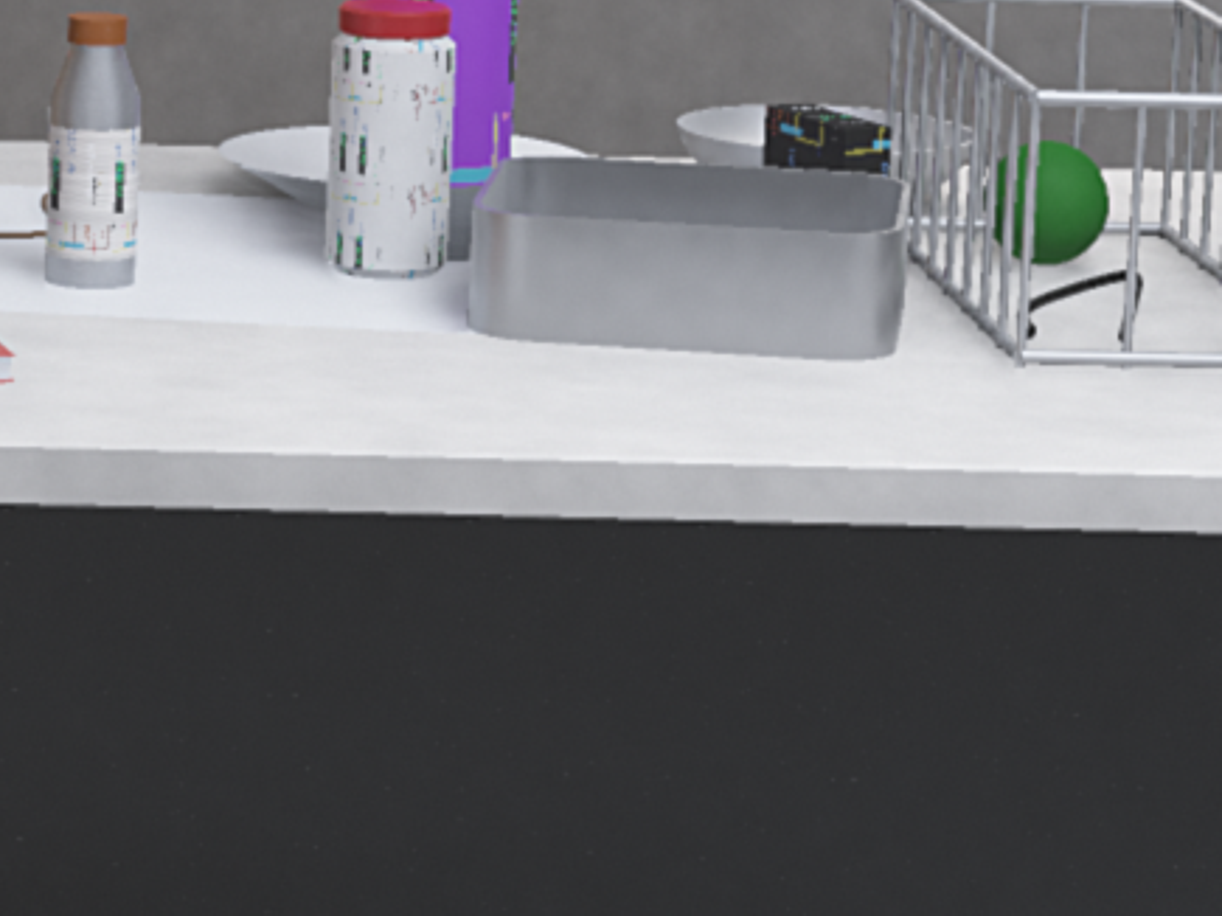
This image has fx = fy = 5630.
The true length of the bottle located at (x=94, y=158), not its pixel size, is 14 centimetres.
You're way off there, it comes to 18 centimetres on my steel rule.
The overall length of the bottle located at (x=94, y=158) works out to 18 centimetres.
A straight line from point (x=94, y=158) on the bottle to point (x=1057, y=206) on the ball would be 67 centimetres long.
